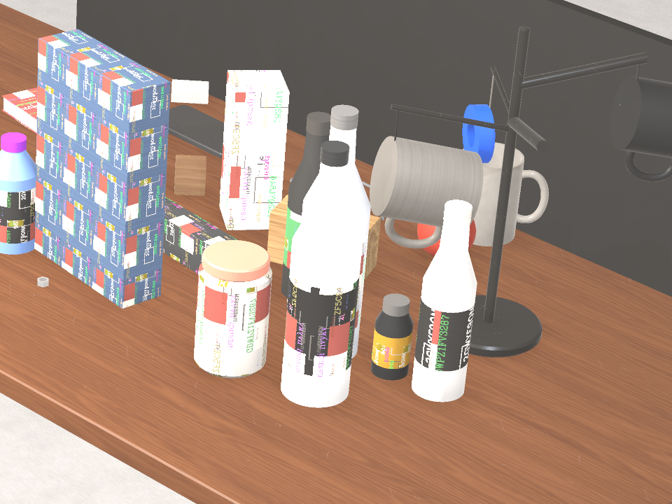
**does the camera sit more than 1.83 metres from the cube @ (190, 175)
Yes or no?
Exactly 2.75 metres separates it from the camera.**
Yes.

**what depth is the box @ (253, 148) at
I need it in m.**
2.65 metres.

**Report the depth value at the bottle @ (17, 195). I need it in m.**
2.55 metres.

